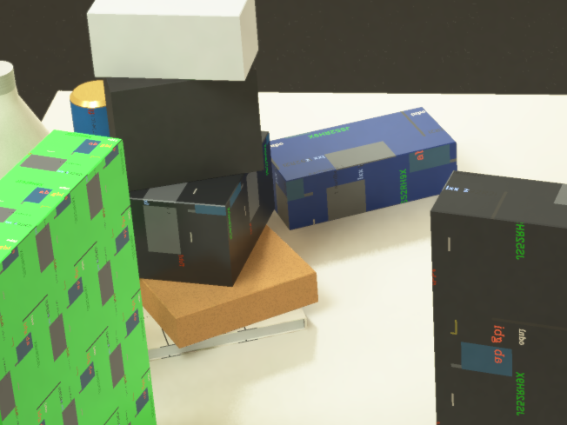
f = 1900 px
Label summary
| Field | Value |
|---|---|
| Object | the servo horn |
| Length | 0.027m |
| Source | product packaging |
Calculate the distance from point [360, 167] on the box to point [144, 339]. 0.44m
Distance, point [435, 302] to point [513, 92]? 2.52m
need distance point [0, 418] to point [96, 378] 0.13m
